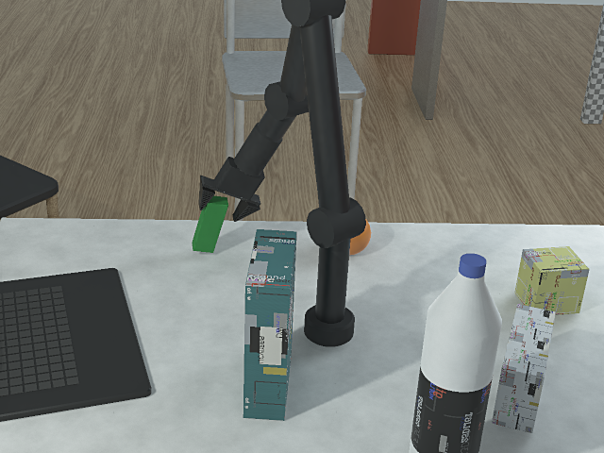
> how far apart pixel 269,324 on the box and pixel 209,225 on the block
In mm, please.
440
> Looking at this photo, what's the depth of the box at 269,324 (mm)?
1181
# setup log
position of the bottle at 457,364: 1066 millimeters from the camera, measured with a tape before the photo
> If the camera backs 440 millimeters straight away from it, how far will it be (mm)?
1506
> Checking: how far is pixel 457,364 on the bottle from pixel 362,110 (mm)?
3032
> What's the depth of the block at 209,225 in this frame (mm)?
1586
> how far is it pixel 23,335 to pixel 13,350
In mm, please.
38
